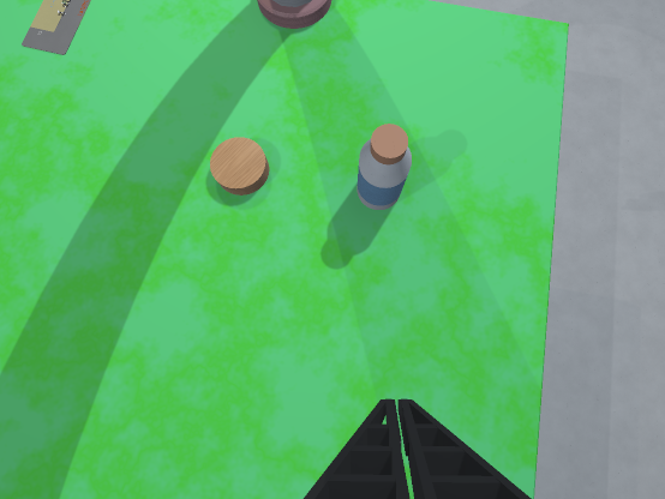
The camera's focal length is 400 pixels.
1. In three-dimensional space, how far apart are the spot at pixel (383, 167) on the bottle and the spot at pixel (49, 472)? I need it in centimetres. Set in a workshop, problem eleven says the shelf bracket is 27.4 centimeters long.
40.4 centimeters.
